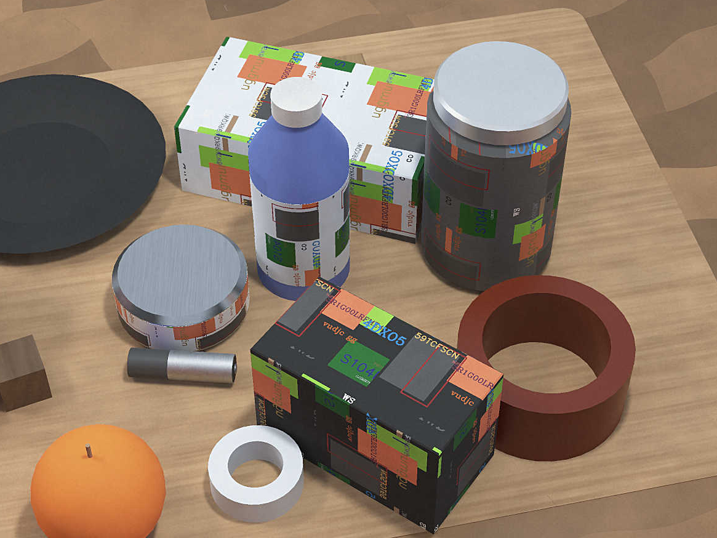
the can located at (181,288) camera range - 908 millimeters
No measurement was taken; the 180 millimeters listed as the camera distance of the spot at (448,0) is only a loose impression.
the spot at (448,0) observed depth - 1154 millimeters
